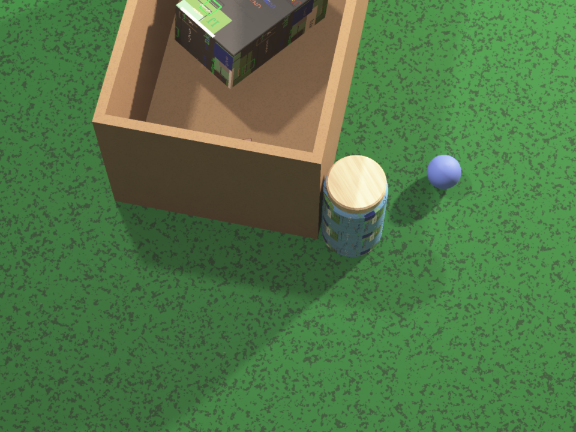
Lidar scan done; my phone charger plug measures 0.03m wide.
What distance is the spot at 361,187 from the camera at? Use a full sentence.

The spot at 361,187 has a depth from the camera of 1.61m.

